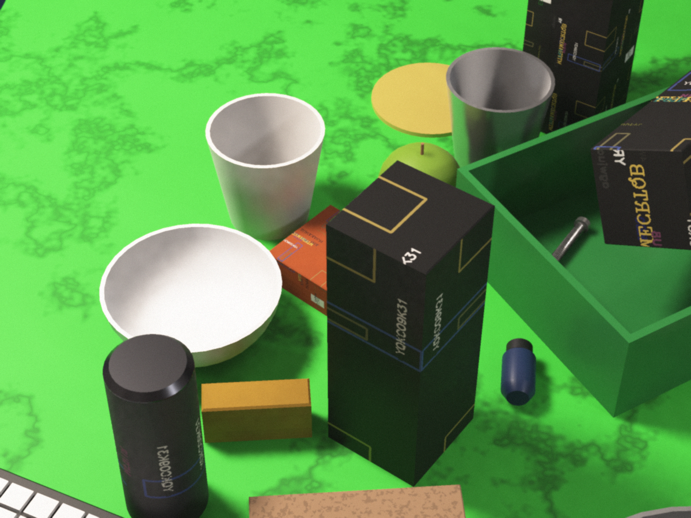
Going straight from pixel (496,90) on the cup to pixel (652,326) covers 29.4 centimeters.
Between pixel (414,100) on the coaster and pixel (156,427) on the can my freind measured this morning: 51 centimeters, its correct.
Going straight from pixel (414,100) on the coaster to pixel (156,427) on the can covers 51 centimeters.
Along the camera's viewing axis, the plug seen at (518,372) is 99.4 centimeters out.
